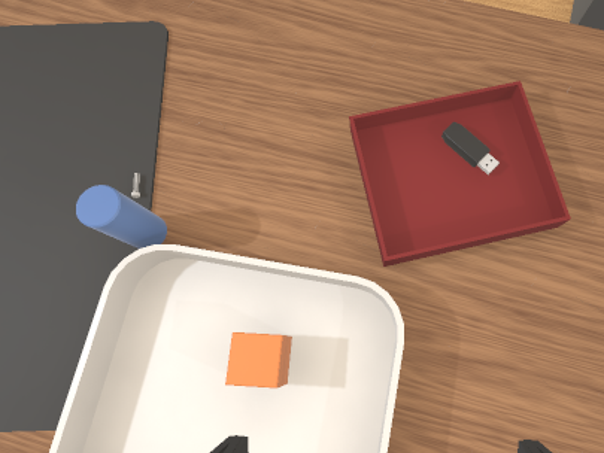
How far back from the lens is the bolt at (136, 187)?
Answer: That's 13.4 inches.
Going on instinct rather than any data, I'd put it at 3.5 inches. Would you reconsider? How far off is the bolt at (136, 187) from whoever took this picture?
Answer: About 13.4 inches from the camera.
